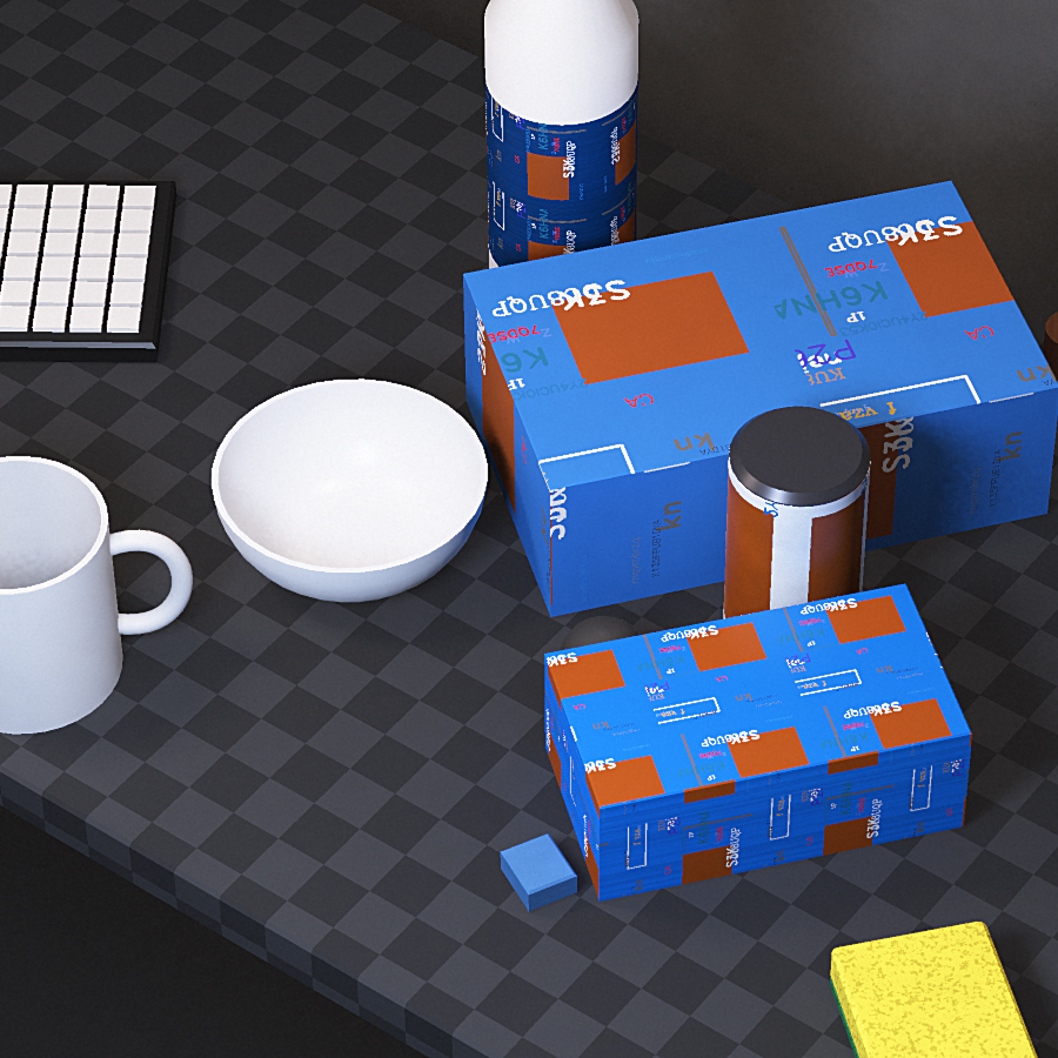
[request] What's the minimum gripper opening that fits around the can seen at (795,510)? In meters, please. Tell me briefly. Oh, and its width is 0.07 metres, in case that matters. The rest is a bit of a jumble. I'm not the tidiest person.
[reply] 0.07 metres wide.
